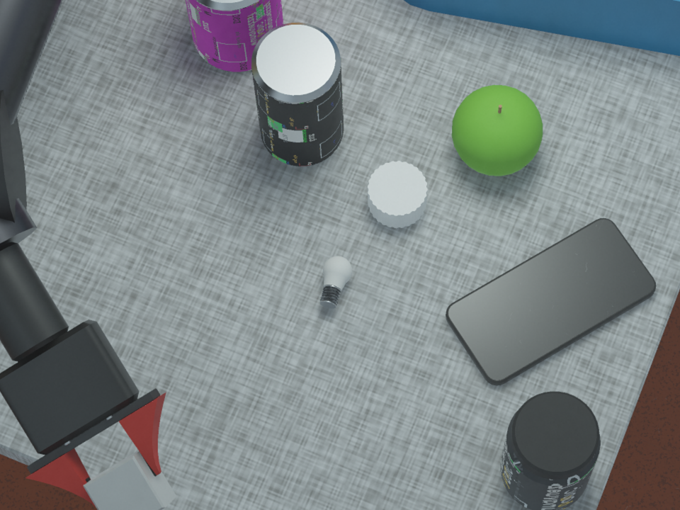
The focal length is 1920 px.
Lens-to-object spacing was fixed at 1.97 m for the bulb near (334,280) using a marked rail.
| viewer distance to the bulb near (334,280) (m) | 1.97 |
